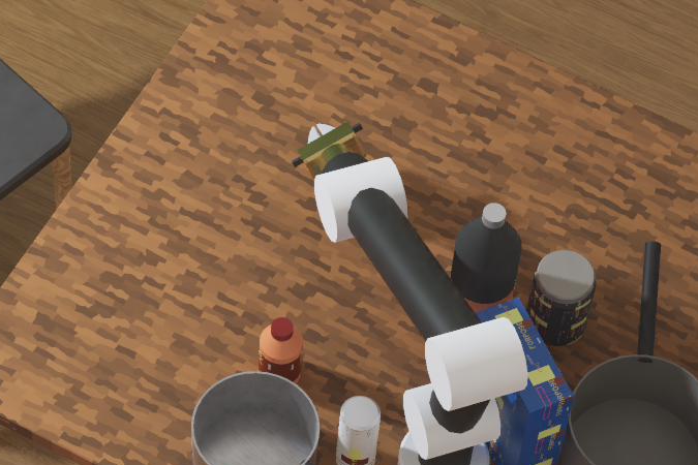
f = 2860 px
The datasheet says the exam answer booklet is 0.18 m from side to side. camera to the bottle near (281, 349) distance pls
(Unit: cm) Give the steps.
Real span ≈ 5.7 cm
Edges: (260, 348), (302, 351)
Apparent span = sqrt((302 - 260)^2 + (351 - 348)^2) = 42 px
Depth = focal length * real span / apparent span = 2860 * 5.7 / 42 = 388.1 cm
